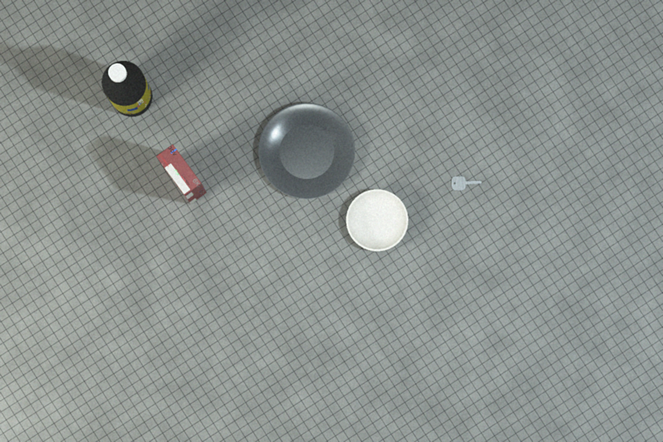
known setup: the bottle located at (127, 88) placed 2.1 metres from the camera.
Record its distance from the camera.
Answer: 2.1 metres
